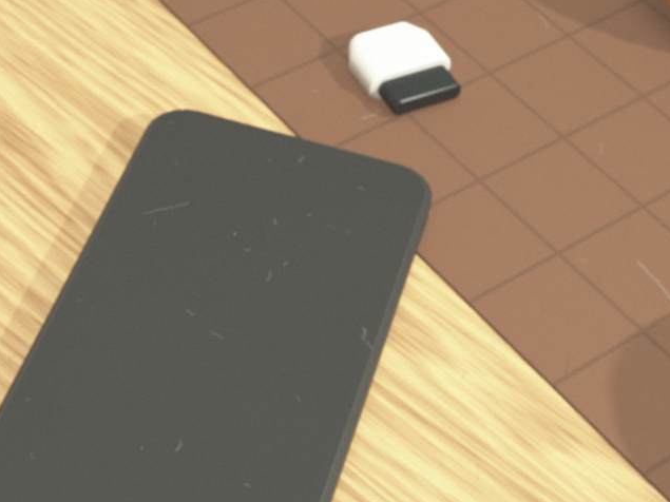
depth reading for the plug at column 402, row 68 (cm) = 47
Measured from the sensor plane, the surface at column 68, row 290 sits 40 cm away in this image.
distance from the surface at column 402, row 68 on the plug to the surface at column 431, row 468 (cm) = 12
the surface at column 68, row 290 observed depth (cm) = 40
